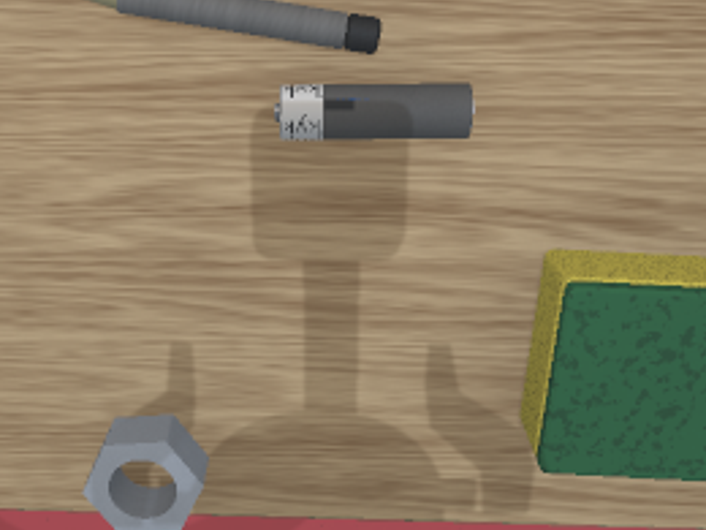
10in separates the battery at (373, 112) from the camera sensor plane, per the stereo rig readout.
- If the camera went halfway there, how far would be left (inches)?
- 5in
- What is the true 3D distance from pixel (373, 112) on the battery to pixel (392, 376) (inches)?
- 3.2in
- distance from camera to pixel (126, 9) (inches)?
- 9.8in
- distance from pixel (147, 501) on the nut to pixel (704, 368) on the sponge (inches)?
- 6.4in
